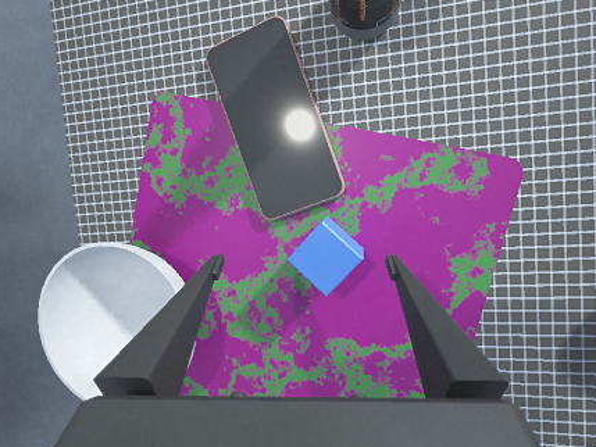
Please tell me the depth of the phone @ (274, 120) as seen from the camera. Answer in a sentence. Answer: It's 239 millimetres away.
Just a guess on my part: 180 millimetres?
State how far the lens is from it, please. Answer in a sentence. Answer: Its depth is about 239 millimetres.
